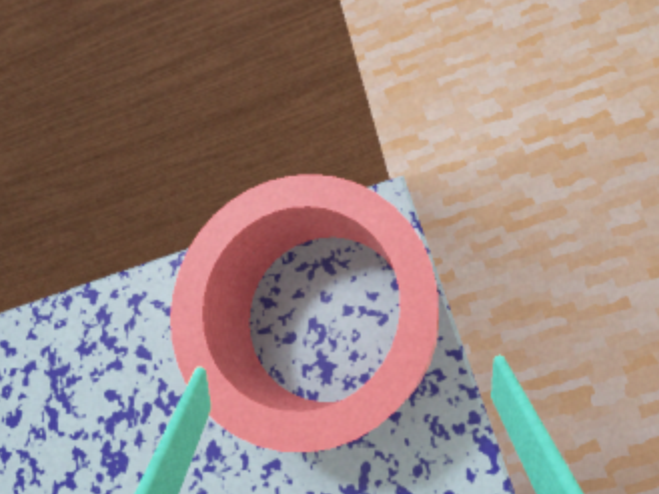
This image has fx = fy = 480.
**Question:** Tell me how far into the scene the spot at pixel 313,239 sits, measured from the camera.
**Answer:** 23.5 cm

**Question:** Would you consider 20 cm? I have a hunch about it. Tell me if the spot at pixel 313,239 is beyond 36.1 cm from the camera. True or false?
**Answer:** false

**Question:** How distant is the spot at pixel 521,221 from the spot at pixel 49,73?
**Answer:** 89.9 cm

